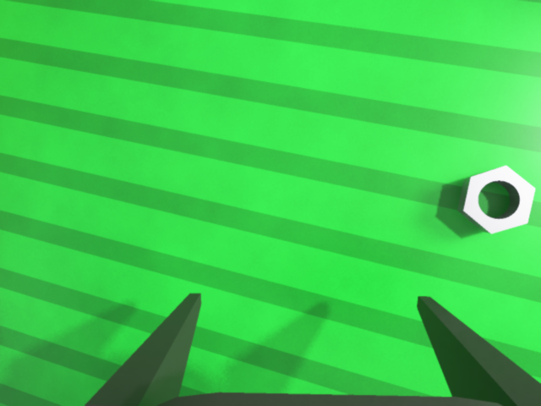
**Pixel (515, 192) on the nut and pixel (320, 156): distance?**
approx 87 millimeters

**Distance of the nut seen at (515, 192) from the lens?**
The nut seen at (515, 192) sits about 190 millimeters away.

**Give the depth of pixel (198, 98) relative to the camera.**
Roughly 231 millimeters from the viewpoint.

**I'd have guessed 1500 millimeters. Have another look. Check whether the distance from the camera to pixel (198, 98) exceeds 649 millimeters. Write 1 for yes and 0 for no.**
0

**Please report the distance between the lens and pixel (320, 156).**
Roughly 218 millimeters.

